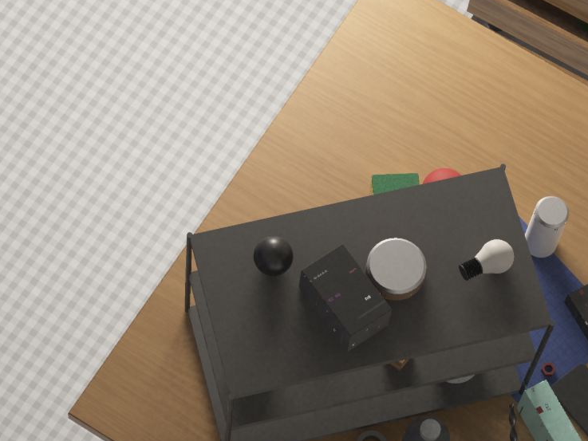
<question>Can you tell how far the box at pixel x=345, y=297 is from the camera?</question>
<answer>11 ft</answer>
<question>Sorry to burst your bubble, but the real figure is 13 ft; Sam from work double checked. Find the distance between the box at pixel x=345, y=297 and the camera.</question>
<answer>13 ft</answer>
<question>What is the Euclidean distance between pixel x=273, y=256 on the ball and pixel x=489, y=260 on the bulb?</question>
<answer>1.2 ft</answer>
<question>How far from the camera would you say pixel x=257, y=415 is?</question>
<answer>13.6 ft</answer>
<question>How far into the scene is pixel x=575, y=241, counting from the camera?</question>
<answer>14.8 ft</answer>
